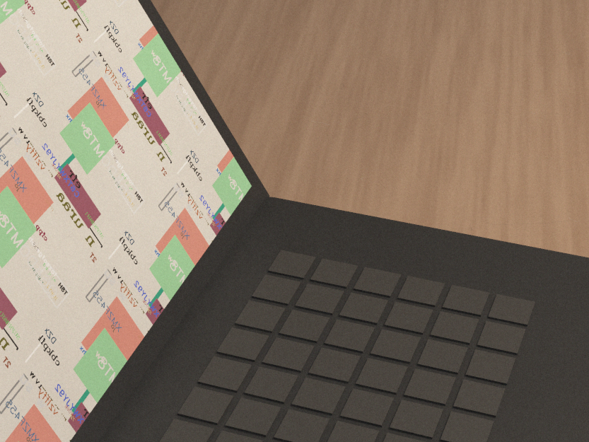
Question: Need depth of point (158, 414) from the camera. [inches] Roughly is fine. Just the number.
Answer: 20

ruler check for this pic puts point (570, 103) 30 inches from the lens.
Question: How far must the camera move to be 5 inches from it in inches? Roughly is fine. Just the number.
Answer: 25

